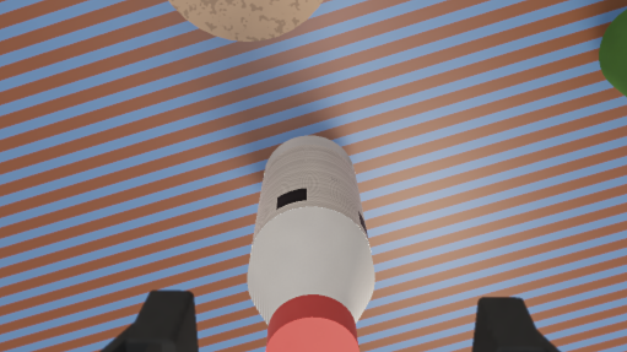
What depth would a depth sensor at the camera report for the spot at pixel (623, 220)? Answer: 35cm.
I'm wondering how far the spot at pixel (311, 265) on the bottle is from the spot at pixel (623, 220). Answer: 22cm.
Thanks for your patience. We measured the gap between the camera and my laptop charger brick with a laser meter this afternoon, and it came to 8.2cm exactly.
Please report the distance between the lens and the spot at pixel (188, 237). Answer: 35.1cm.
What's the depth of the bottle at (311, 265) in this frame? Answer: 21.8cm.
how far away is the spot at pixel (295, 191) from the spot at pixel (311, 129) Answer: 7.3cm.
